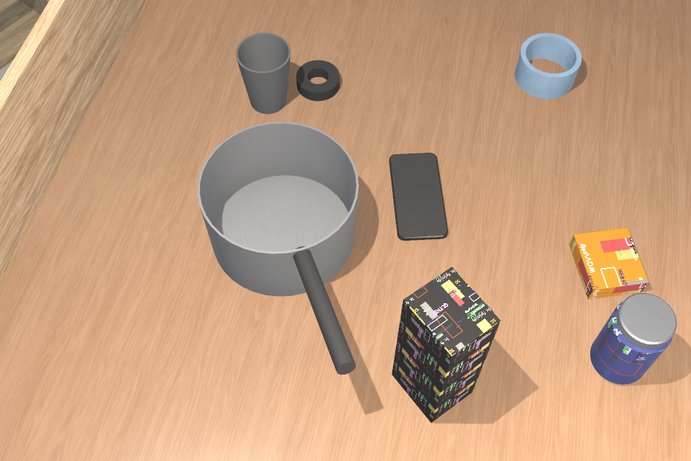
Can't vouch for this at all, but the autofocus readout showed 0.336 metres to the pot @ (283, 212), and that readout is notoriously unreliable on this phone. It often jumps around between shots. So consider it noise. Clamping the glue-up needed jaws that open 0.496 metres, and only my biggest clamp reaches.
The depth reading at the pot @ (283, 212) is 1.115 metres.
